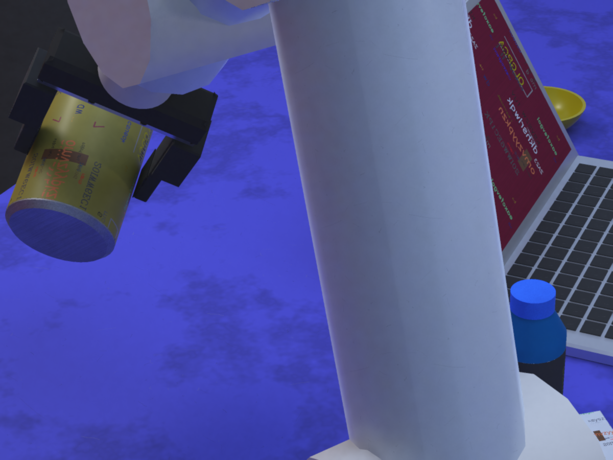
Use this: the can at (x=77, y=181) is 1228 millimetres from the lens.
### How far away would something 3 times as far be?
3684 millimetres

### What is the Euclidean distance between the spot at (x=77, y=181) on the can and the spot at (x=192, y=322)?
Approx. 328 millimetres

